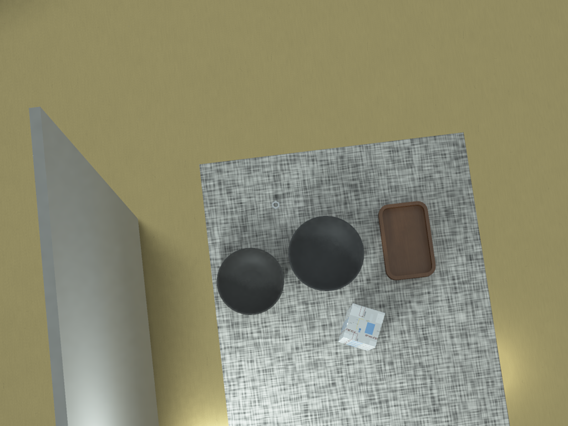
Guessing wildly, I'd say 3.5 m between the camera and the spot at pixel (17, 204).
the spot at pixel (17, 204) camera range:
3 m
